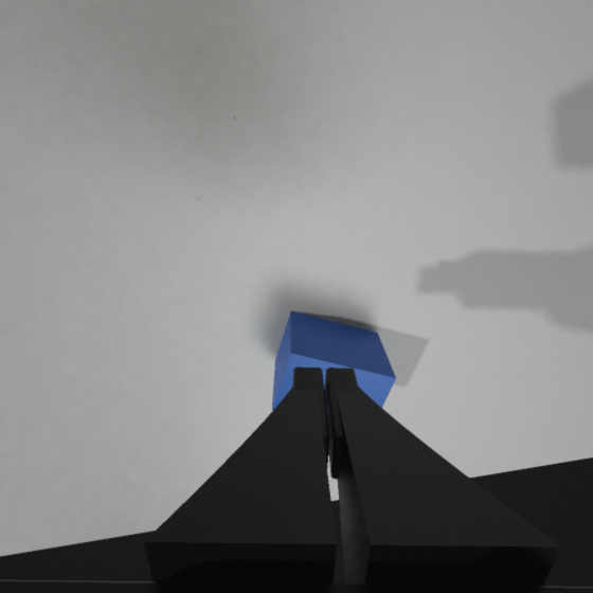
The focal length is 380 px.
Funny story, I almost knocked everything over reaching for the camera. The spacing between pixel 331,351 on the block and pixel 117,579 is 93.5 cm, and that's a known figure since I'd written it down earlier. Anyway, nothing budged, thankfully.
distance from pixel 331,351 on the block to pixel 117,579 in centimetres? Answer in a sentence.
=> The 3D distance between pixel 331,351 on the block and pixel 117,579 comes to 93.5 cm.
